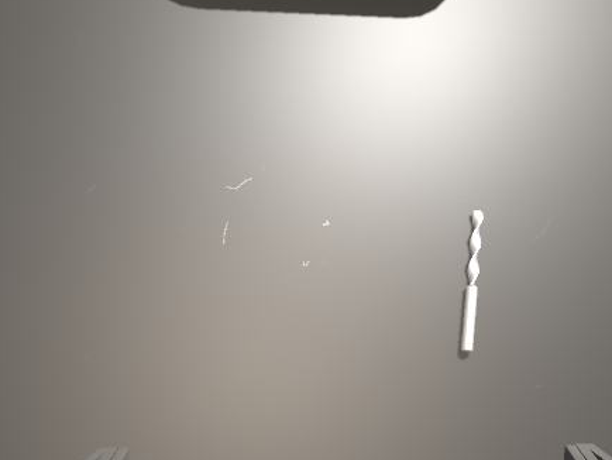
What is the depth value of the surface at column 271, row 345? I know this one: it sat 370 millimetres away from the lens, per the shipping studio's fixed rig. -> 370 millimetres
